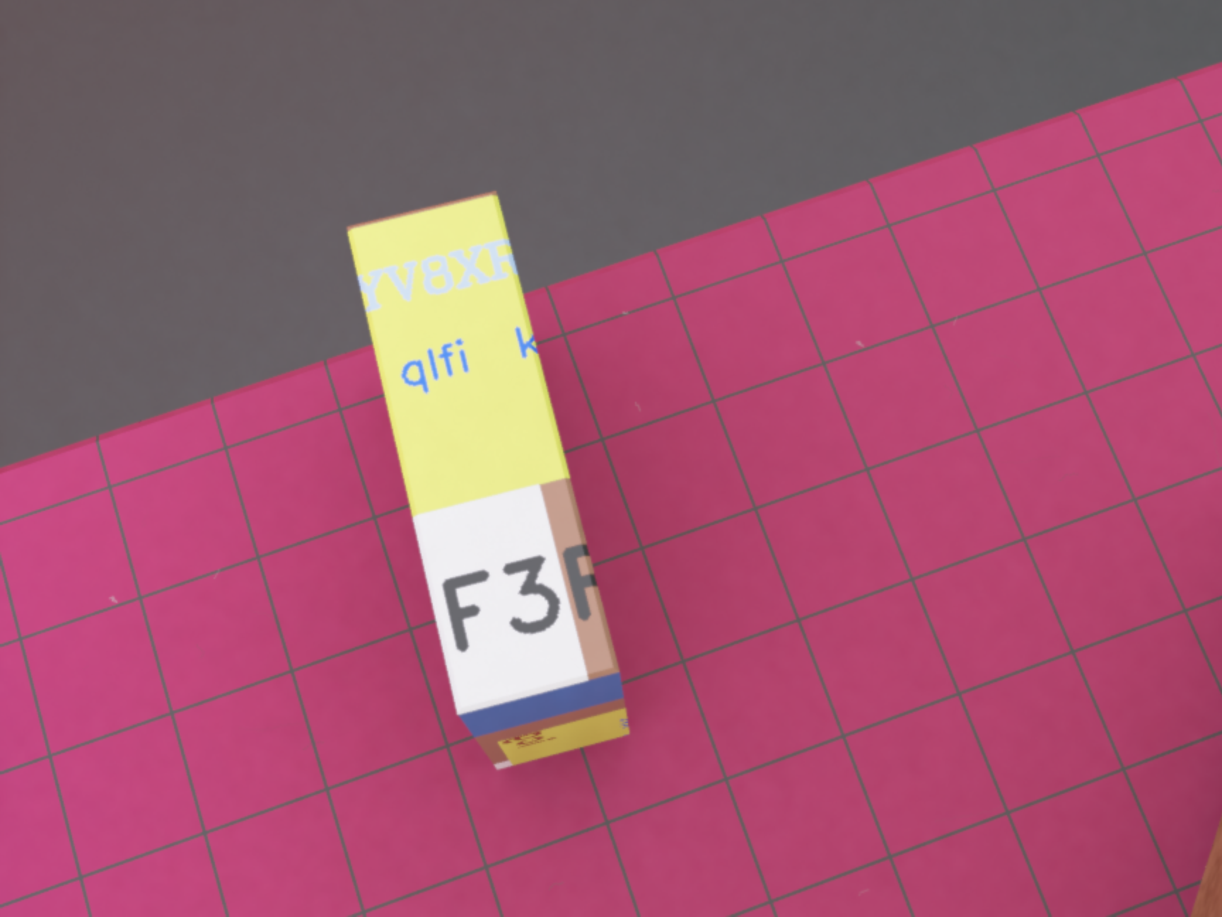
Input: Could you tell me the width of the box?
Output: 26 mm.
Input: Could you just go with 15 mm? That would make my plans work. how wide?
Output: 26 mm.
